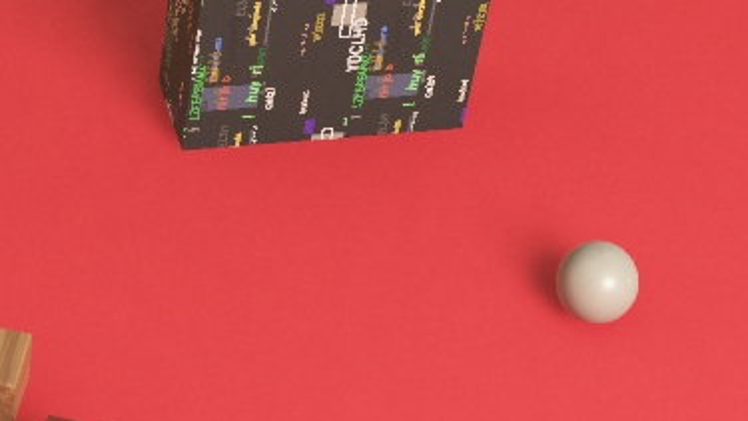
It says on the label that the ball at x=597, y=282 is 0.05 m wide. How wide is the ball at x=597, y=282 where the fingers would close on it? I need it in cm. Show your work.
Physical size = 5.0 cm, as given
There's nothing to calculate: the width is 5.0 cm.
